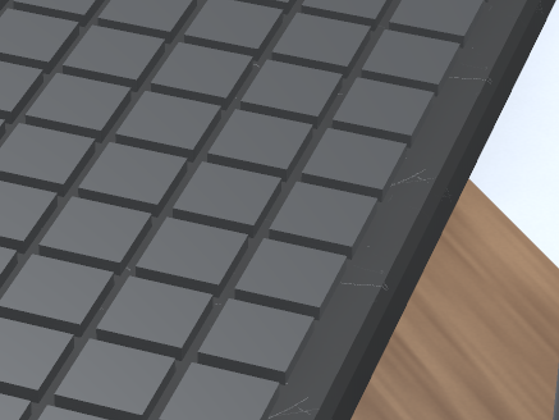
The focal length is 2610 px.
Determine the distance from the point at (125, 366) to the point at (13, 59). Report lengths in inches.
4 inches
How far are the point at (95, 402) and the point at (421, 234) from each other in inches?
3.1 inches
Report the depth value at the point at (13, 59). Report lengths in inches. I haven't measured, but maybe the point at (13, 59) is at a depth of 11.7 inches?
20.8 inches
